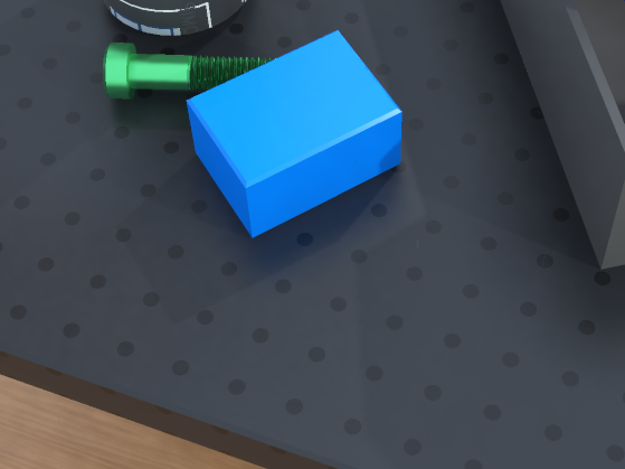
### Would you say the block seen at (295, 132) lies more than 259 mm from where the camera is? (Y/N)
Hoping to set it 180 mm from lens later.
Y

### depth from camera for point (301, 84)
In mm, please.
approx. 574 mm

